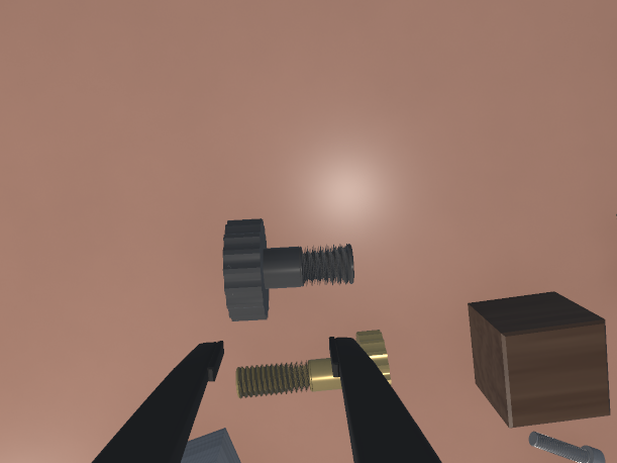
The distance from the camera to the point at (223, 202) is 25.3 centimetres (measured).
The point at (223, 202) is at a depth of 25.3 centimetres.
